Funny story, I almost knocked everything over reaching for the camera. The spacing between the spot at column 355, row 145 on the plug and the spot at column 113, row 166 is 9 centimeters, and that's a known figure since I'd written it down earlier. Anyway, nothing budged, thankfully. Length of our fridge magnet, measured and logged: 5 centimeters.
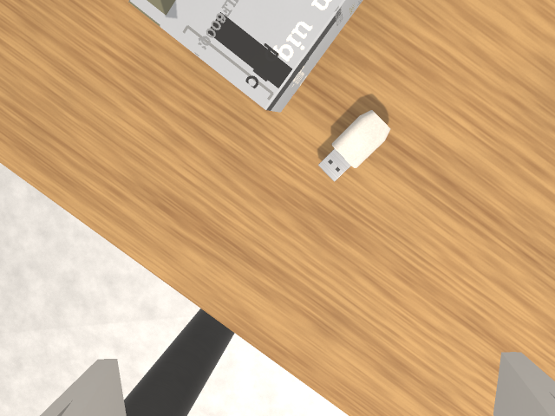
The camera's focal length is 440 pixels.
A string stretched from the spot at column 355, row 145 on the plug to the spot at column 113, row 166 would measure 9 centimeters.
